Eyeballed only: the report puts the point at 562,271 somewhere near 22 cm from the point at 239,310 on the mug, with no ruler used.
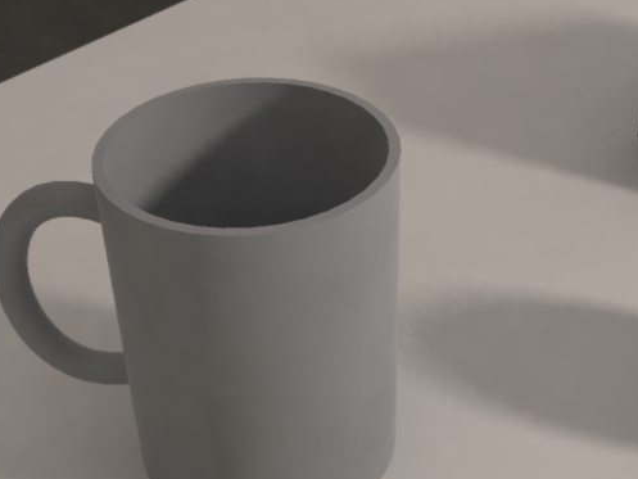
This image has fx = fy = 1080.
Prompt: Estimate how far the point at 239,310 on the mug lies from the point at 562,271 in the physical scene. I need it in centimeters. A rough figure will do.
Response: 18 cm

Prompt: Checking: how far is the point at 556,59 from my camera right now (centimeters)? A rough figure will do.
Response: 54 cm

